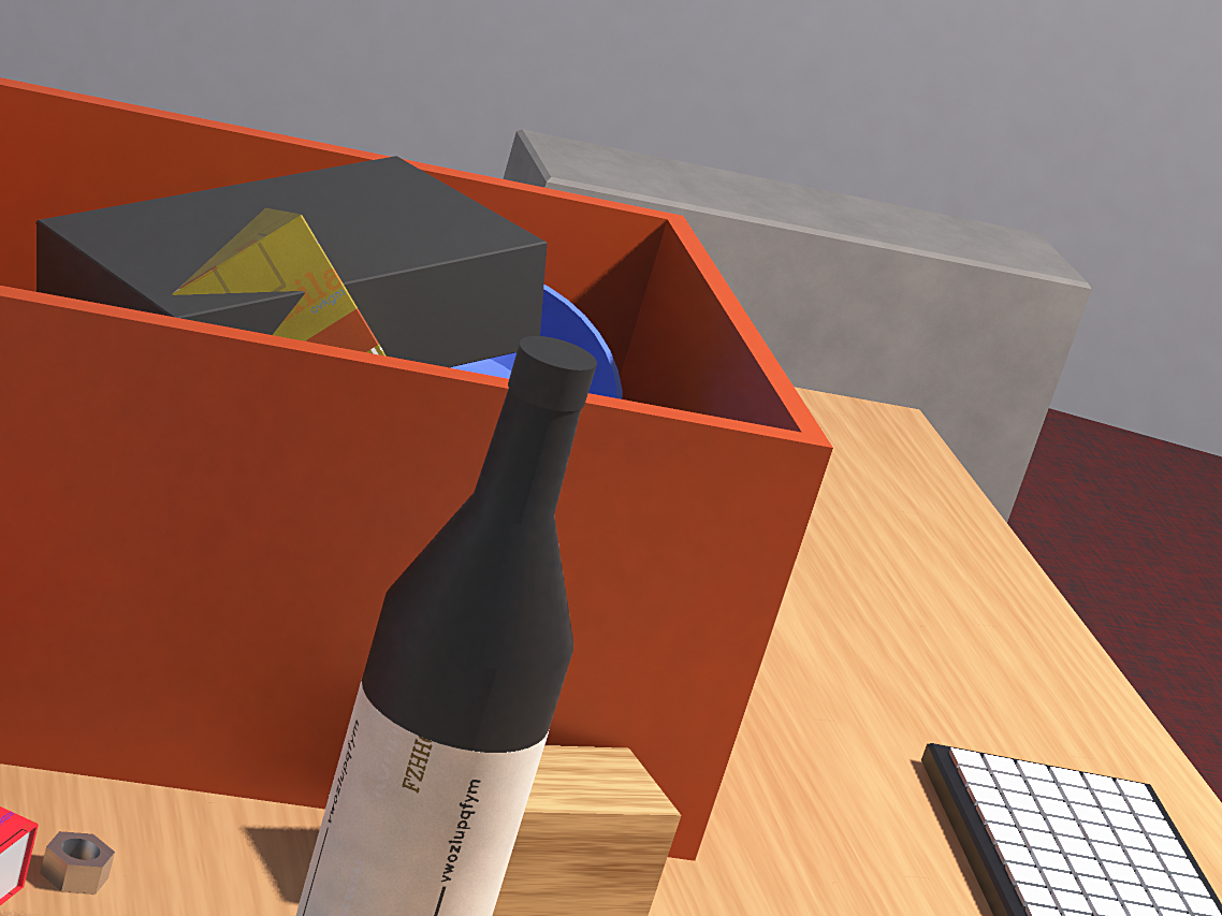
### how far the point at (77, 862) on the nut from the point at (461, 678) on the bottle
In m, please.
about 0.222 meters

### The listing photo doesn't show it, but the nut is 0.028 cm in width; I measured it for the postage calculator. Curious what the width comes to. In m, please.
0.028 cm can't be right. It looks like about 0.028 meters.

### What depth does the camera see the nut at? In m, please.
about 1.247 meters

